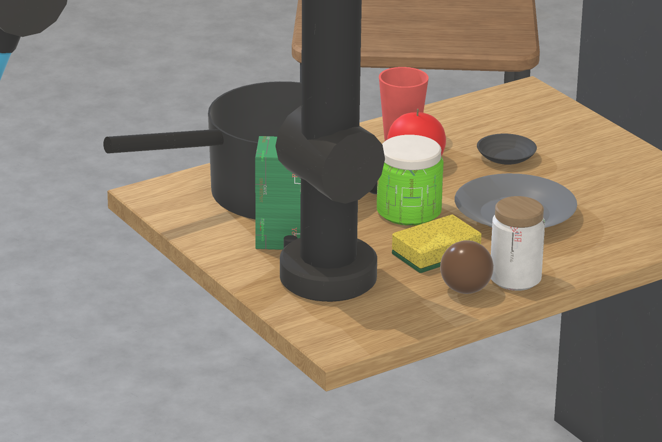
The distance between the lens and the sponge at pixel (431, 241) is 2.92 m.
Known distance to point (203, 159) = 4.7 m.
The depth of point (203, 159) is 4.7 m.
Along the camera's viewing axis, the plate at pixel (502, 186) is 3.12 m out.
